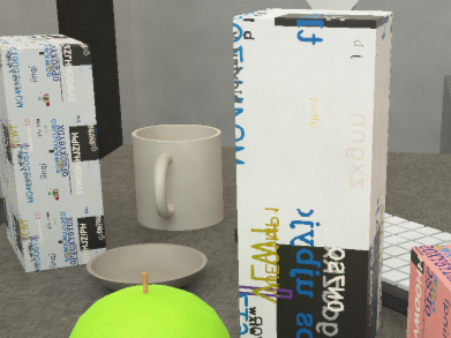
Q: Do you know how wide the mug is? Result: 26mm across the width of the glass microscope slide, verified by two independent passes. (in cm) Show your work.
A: Distance from the camera: about 75.0 cm
Endpoints: (135, 178), (221, 176)
Span in the image = sqrt((221 - 135)^2 + (178 - 176)^2) = 86 px
Focal length: about 860 px
Real span = distance from the camera * span in the image / focal length = 75.0 * 86 / 860 = 7.5 cm
